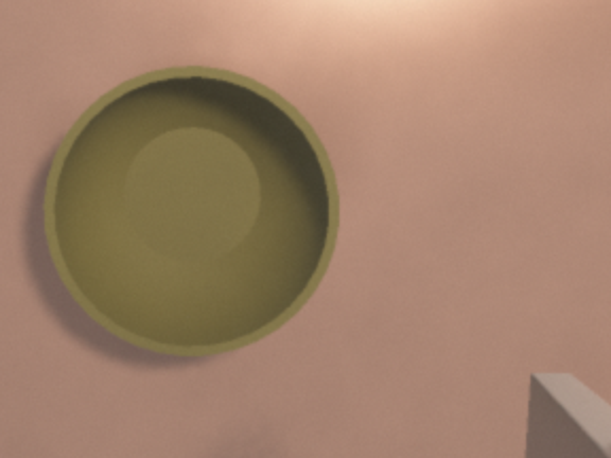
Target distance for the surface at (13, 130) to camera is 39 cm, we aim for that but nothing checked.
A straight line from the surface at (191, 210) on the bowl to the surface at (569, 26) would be 13.2 cm long.
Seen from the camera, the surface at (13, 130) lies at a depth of 28.4 cm.
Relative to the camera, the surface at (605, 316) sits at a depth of 32 cm.
